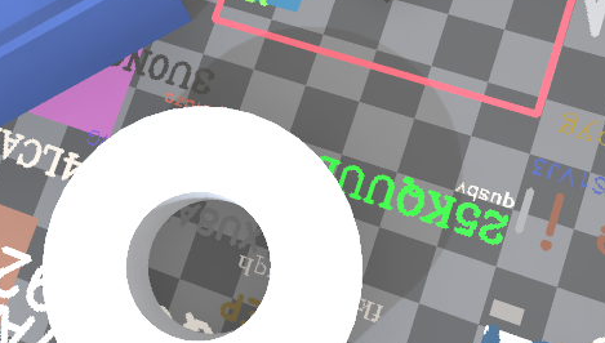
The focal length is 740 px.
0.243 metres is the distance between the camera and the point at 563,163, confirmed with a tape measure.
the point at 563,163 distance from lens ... 0.243 metres
